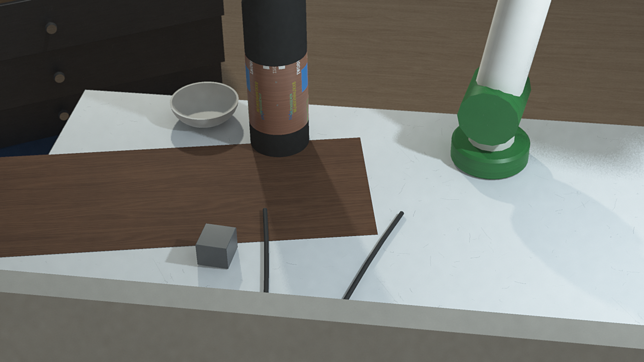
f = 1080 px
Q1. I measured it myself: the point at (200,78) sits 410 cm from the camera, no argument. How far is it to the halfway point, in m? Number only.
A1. 2.05

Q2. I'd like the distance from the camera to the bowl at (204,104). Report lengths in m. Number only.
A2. 2.35

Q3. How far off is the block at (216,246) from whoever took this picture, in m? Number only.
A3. 1.92

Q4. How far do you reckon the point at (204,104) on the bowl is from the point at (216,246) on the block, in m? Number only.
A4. 0.52

